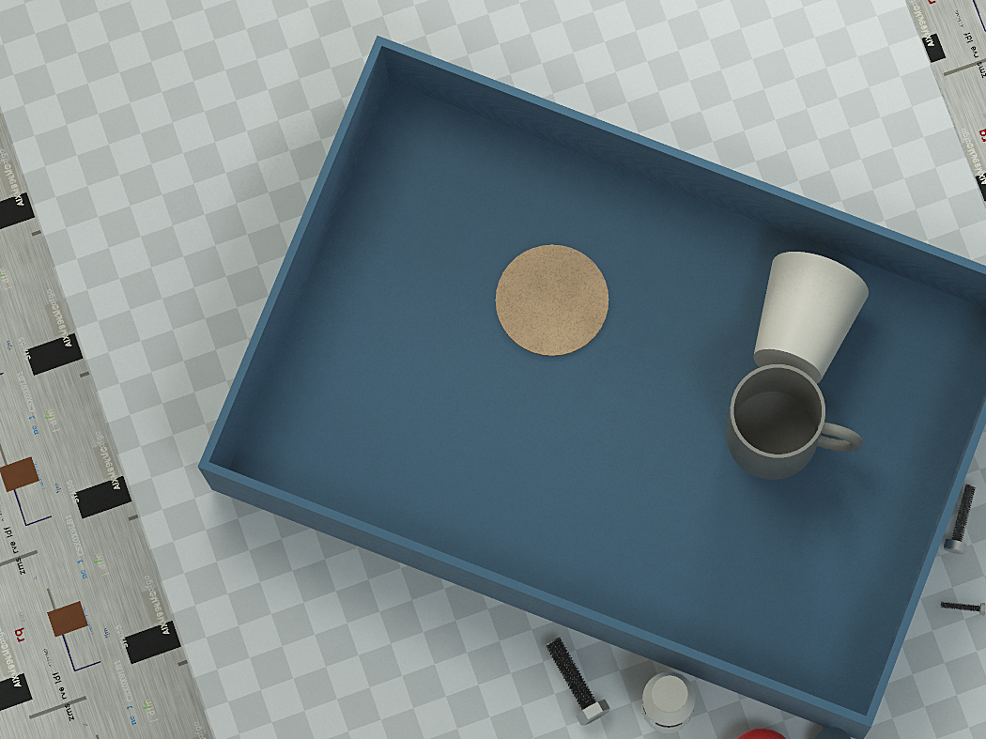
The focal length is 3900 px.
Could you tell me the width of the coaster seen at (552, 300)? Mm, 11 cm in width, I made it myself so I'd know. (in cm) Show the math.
Physical span = 11.0 cm (from the question)
There's nothing to calculate: the width is 11.0 cm.
